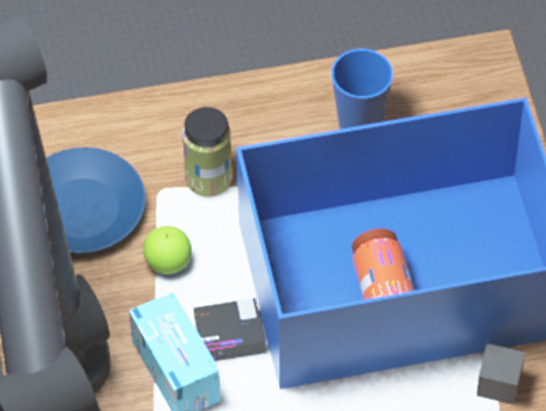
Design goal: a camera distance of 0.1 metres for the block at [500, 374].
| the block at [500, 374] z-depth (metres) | 3.2 |
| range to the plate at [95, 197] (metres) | 3.4 |
